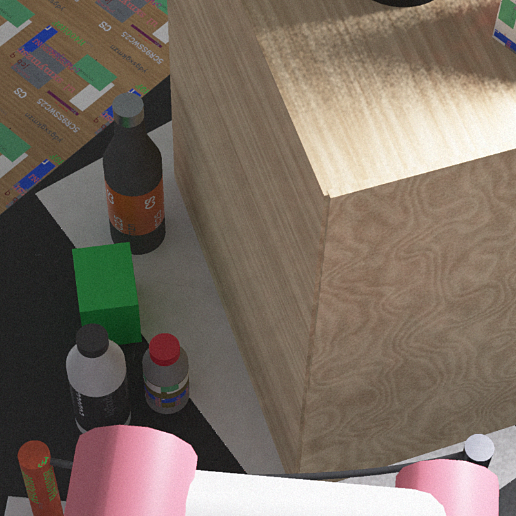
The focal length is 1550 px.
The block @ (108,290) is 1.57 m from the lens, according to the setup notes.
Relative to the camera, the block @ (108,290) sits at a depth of 1.57 m.
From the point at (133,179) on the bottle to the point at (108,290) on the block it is 0.12 m.
